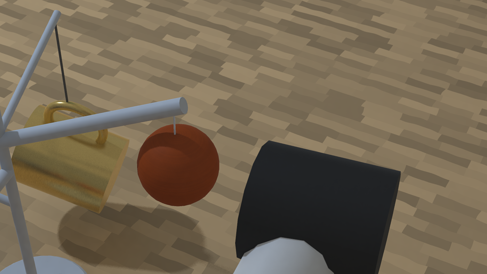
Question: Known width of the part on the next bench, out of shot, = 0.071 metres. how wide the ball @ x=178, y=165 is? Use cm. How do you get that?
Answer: Distance ≈ 63.3 cm
Endpoints: (149, 194), (207, 136)
Apparent size = √((207 - 149)² + (194 - 136)²) = 82 px
Focal length ≈ 800 px
Actual size = distance × apparent size / focal length = 63.3 × 82 / 800 = 6.5 cm
